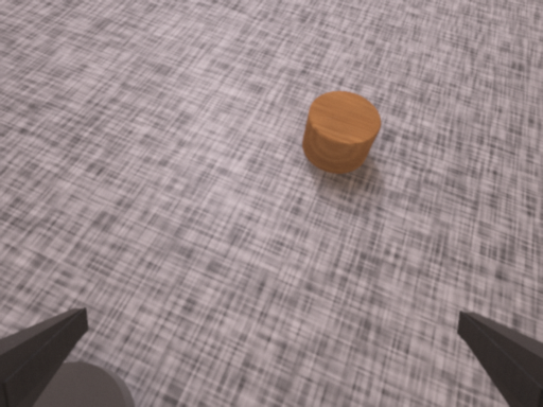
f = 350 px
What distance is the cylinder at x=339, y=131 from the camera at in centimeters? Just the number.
21.5
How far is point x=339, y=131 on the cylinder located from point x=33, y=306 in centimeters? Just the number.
19.7
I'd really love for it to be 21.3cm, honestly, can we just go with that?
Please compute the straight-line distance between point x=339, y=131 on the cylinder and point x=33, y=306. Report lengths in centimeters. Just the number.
19.7
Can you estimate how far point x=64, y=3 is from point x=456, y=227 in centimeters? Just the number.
36.9
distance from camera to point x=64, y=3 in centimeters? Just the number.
31
